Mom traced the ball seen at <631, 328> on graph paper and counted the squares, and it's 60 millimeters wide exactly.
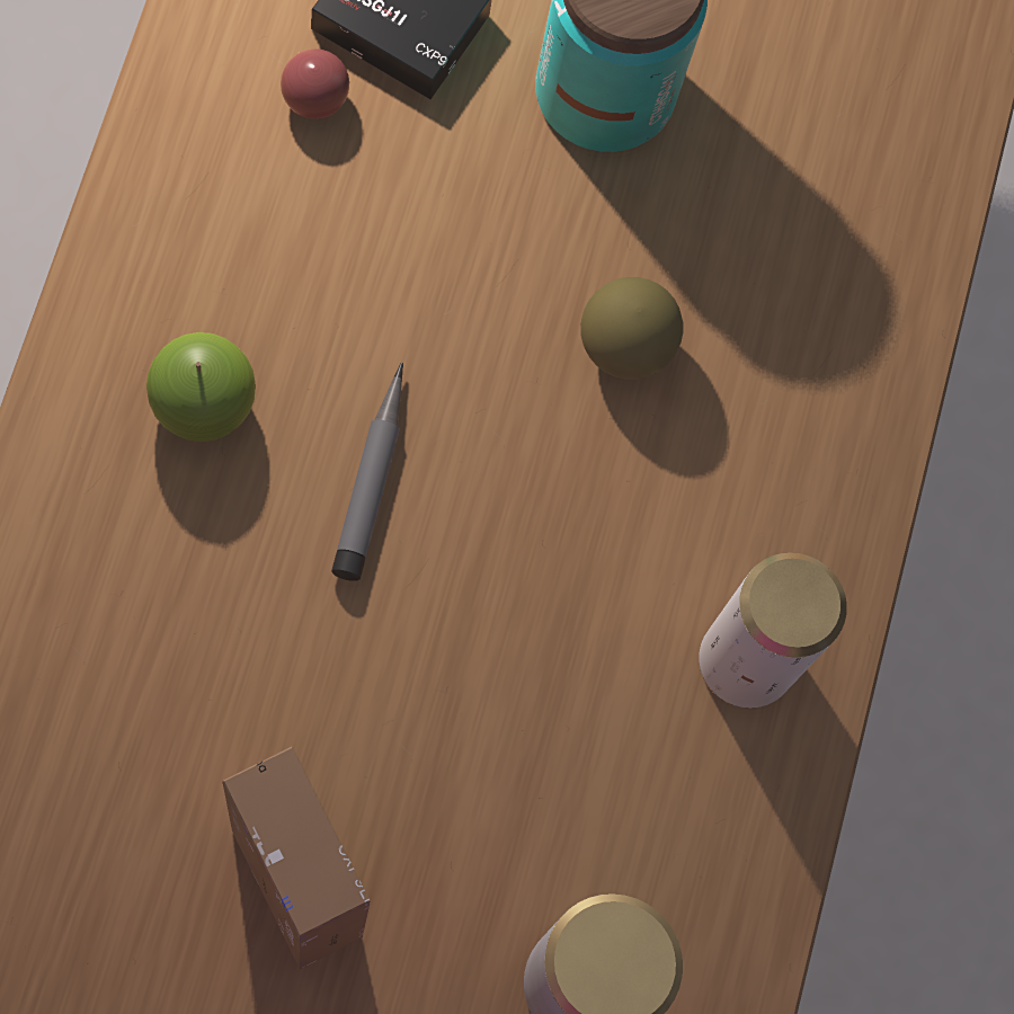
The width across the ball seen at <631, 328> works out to 60 millimeters.
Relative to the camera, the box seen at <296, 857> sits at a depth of 1183 millimeters.
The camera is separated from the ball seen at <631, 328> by 1385 millimeters.
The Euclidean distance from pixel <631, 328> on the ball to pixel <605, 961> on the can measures 381 millimeters.
